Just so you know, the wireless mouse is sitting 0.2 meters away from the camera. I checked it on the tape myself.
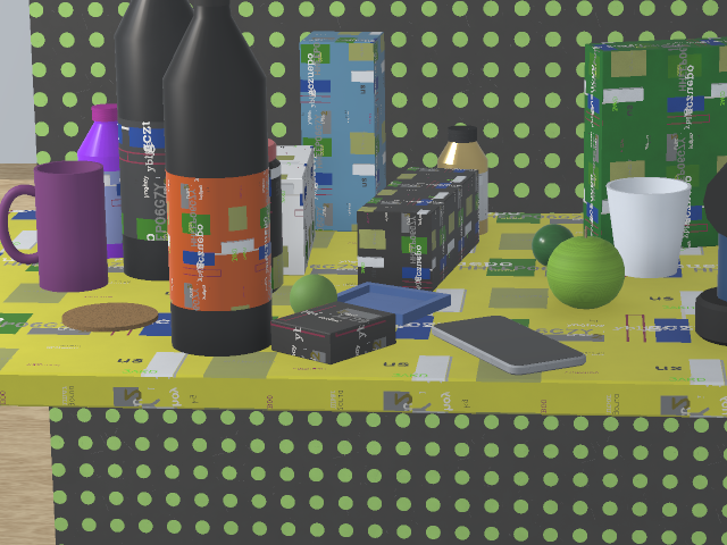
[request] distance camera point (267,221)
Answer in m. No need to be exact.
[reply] 2 meters
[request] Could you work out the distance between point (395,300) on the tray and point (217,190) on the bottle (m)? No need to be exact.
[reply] 0.3 meters
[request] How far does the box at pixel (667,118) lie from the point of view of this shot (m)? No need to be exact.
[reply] 2.3 meters
